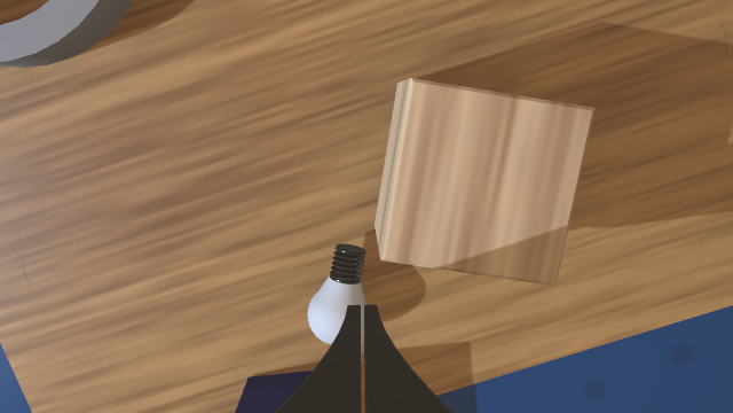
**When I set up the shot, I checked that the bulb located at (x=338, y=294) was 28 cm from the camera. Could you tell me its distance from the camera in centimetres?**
28 cm.

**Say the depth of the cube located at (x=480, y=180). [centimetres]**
22.6 cm.

